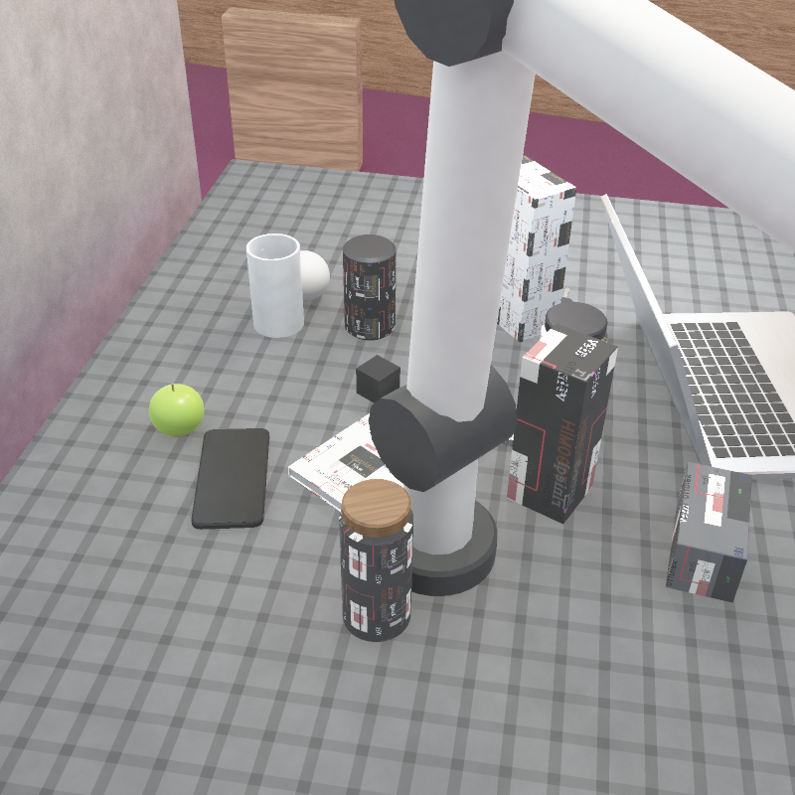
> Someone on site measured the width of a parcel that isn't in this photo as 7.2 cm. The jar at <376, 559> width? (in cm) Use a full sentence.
The jar at <376, 559> measures 6 cm across.
